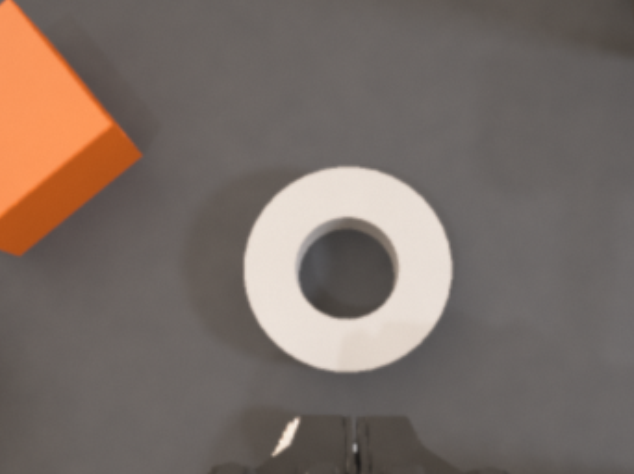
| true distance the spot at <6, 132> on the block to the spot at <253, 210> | 3.2 inches. |
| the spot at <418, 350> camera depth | 9 inches. |
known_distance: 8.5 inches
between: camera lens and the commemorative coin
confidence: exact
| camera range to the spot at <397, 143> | 9.5 inches. |
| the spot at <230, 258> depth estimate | 9.3 inches. |
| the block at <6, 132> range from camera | 8.4 inches. |
